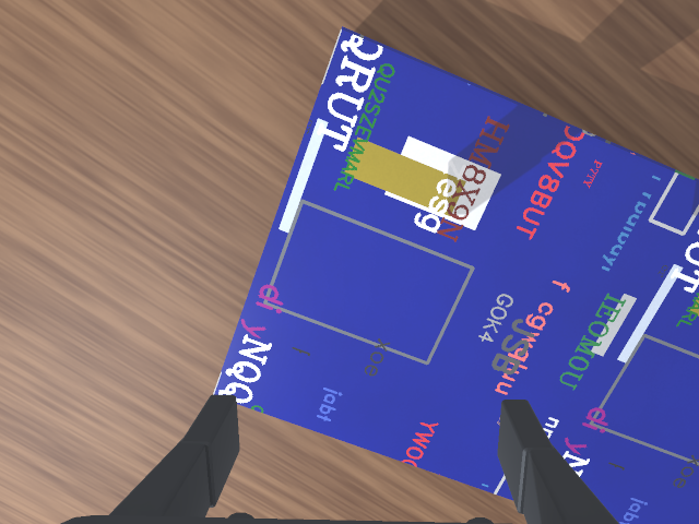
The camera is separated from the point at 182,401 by 240 mm.
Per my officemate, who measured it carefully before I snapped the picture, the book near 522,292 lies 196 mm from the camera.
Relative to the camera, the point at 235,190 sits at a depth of 222 mm.
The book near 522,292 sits 196 mm from the camera.
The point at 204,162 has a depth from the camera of 219 mm.
